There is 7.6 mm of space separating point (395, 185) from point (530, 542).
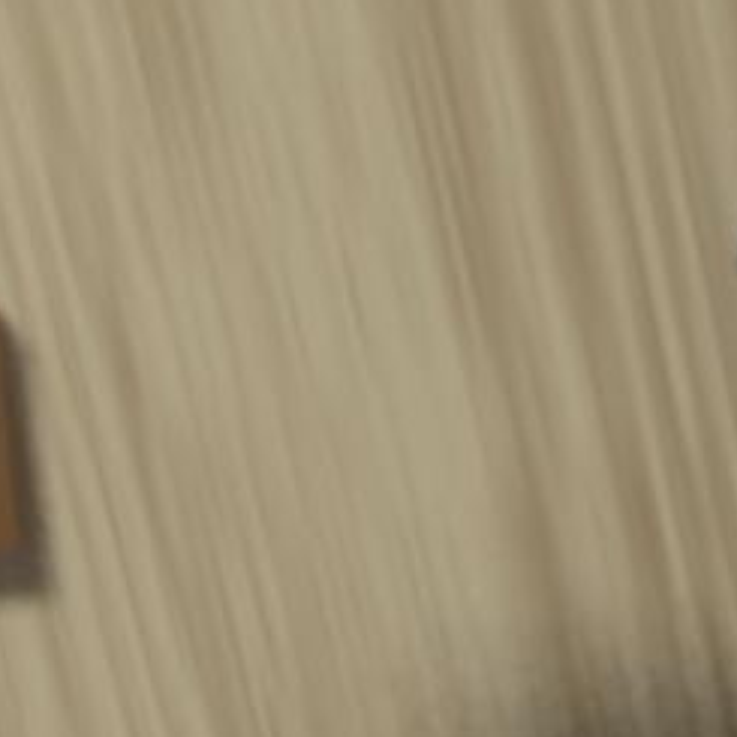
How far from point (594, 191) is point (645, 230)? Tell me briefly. About 1.2 cm apart.
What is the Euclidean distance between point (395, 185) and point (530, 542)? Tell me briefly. I think there's been a mix-up: it looks like 7.6 cm, not 7.6 mm.
